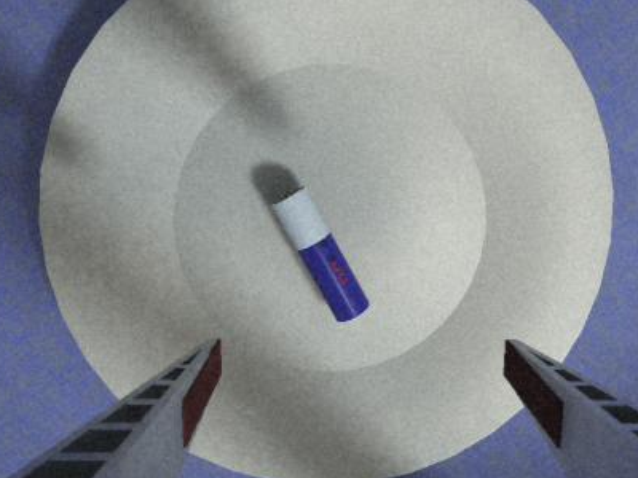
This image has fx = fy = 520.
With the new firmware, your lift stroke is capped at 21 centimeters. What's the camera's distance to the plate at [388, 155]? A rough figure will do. 25 centimeters
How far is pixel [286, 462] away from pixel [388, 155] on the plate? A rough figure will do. 16 centimeters
